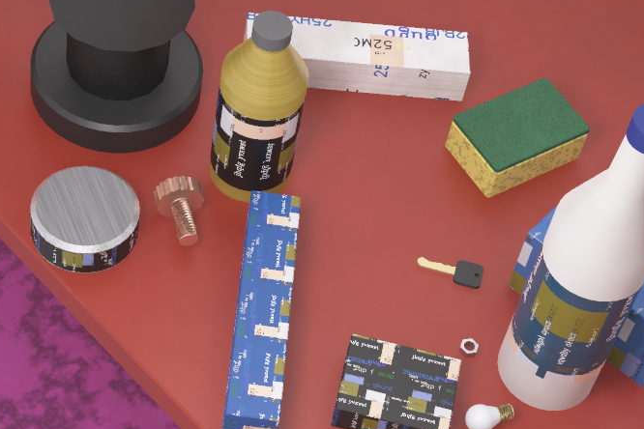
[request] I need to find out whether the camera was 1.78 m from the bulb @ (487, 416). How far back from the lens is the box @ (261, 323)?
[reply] Around 1.278 m.
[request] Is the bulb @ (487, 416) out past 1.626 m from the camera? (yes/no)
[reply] No.
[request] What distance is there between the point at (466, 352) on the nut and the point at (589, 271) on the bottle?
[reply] Around 0.183 m.
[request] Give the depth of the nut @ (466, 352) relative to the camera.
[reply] Around 1.334 m.
